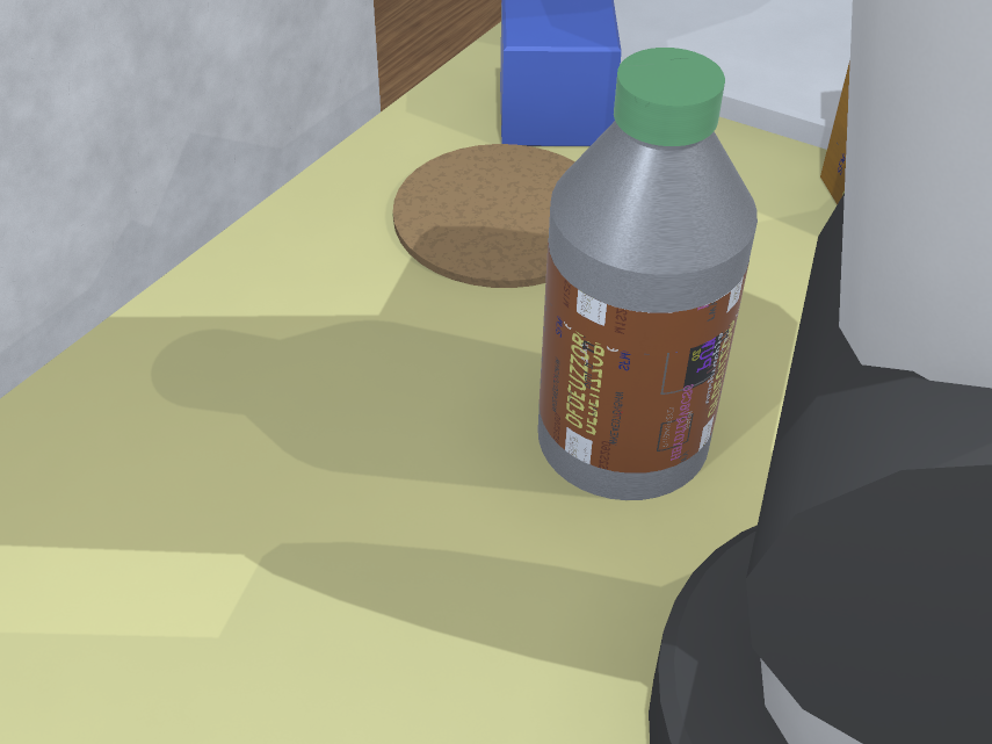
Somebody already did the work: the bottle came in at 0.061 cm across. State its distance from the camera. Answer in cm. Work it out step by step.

0.061 cm can't be right, so I'll go by the picture.
Physical size ~ 6.1 cm
Edge pixels: (548, 253), (741, 293)
Size in the image = sqrt((741 - 548)**2 + (293 - 253)**2) = 197 px
Focal length ~ 1220 px
Distance from the camera = focal length * physical size / size in the image = 1220 * 6.1 / 197 = 37.8 cm
